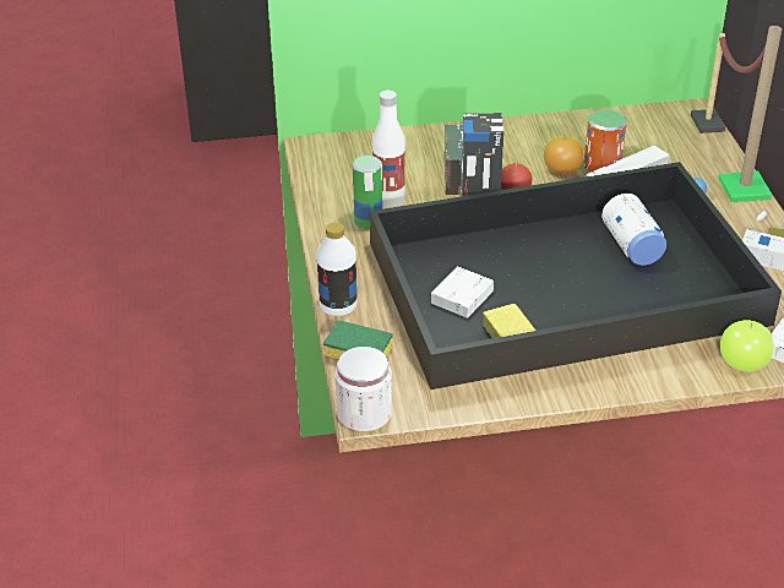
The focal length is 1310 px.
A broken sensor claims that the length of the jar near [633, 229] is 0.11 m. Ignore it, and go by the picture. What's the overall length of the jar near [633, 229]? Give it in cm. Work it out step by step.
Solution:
Distance from the camera ≈ 233.0 cm
Edge pixels: (614, 198), (655, 260)
Size in the image = √((655 − 614)² + (260 − 198)²) = 74 px
True size = distance from the camera × size in the image ÷ focal length = 233.0 × 74 ÷ 1310 = 13.2 cm
